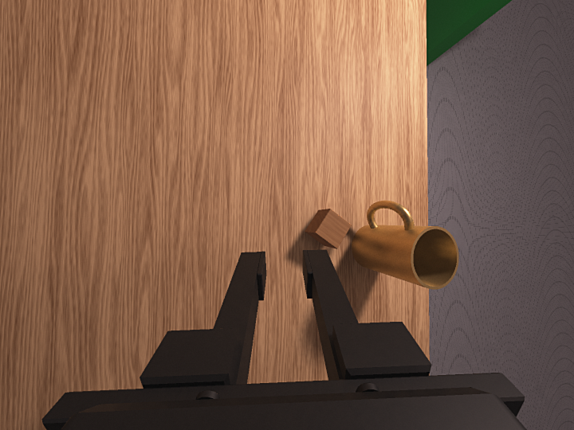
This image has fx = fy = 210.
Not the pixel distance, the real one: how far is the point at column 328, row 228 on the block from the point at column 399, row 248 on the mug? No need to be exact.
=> 3 inches
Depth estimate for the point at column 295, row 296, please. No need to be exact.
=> 11 inches
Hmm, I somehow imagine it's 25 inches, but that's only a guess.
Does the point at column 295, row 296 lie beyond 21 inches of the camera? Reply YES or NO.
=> NO
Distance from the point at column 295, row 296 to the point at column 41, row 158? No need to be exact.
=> 13 inches
